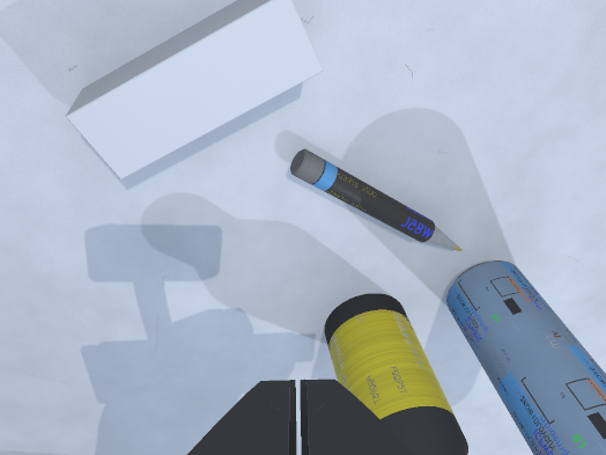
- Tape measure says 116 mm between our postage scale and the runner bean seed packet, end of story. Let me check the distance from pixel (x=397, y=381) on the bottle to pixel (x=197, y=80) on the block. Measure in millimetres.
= 183
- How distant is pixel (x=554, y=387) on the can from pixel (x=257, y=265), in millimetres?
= 166
